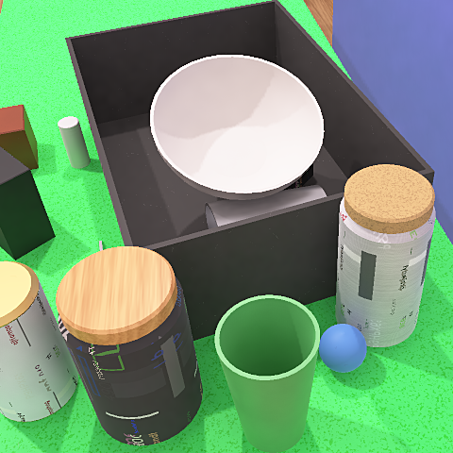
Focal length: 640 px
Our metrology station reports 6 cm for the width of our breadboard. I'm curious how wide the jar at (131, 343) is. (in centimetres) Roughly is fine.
~8 cm
